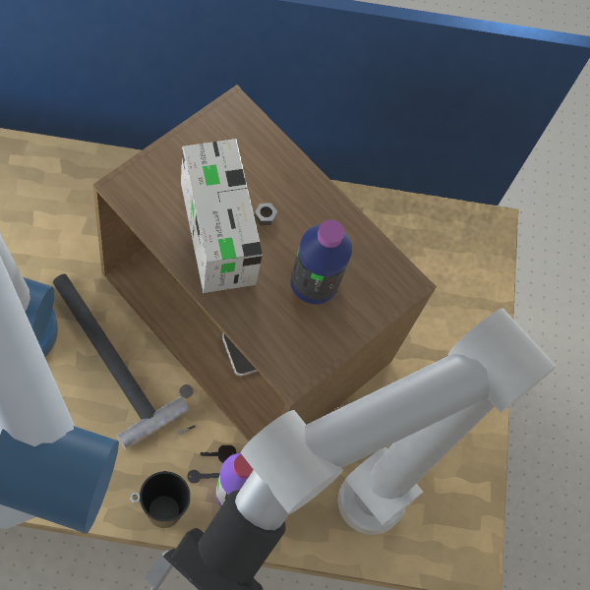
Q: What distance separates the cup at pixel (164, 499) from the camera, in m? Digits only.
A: 1.56
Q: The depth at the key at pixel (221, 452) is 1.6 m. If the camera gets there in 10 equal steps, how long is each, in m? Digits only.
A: 0.16
